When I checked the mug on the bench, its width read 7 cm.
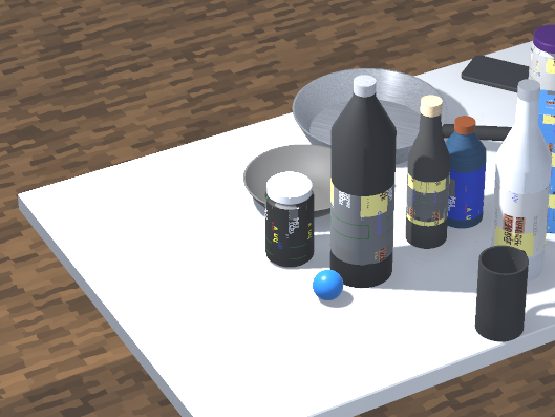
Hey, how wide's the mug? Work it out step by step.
True size = 7.0 cm (as stated)
There's nothing to calculate: the width is 7.0 cm.
